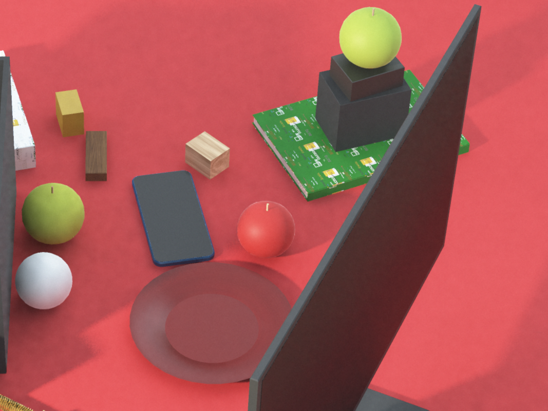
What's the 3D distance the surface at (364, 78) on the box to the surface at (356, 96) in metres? It's about 0.03 metres.
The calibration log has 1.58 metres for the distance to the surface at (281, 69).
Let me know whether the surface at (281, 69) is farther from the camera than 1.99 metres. No
